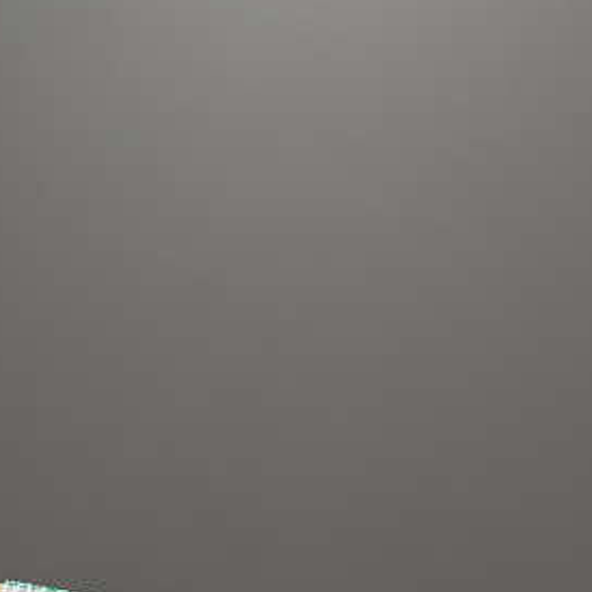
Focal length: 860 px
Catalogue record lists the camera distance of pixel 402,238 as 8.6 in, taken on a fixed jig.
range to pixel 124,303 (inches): 8
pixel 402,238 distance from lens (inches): 8.6
